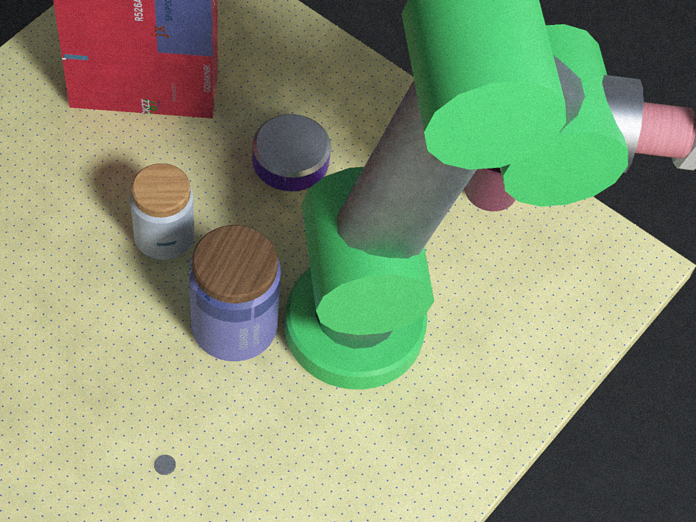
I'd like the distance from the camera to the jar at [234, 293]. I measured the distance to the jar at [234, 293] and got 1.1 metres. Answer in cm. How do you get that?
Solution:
Depth ≈ 110.0 cm (given)
So the depth is 110.0 cm.
